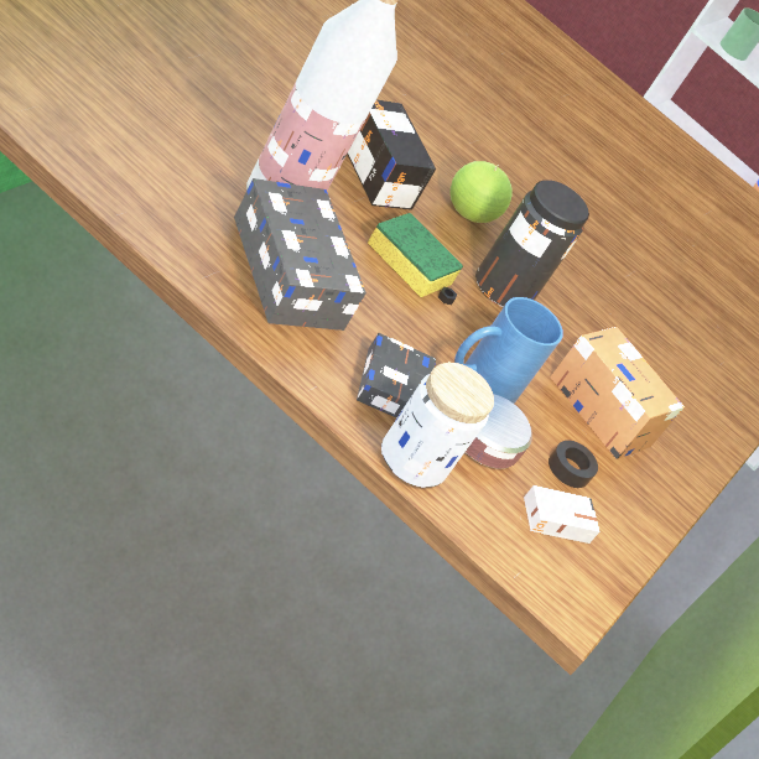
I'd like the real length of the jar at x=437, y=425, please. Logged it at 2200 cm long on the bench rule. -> That 2200 cm doesn't fit this picture. I'd estimate 13 cm.
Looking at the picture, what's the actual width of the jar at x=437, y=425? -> It's about 7 cm across.
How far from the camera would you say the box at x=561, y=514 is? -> It's 149 cm away.
